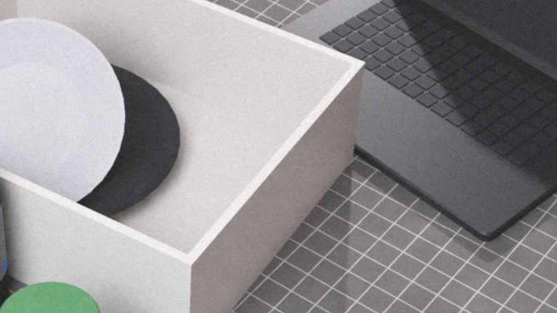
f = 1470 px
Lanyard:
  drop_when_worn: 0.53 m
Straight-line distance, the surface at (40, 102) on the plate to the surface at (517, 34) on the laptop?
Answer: About 0.51 m apart.
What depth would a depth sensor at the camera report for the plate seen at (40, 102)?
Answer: Maybe 1.33 m.
